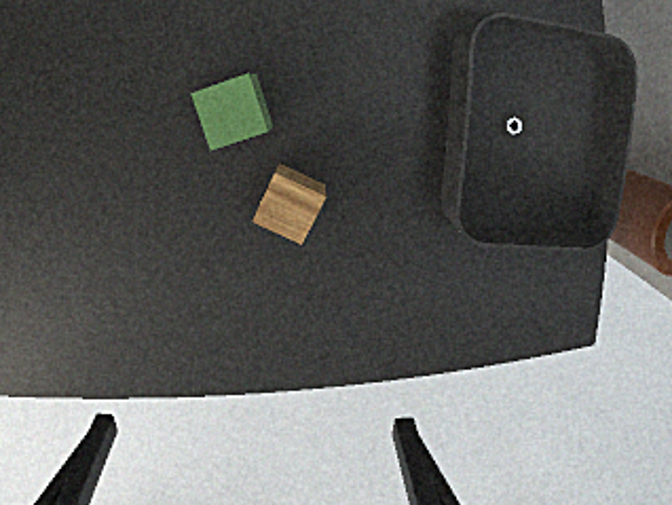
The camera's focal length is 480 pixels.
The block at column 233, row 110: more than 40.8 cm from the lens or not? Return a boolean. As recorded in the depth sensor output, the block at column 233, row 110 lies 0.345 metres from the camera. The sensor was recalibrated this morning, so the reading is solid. False
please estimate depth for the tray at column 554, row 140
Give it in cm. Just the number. 40.5
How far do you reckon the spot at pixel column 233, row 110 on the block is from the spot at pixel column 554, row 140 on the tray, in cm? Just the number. 28.8
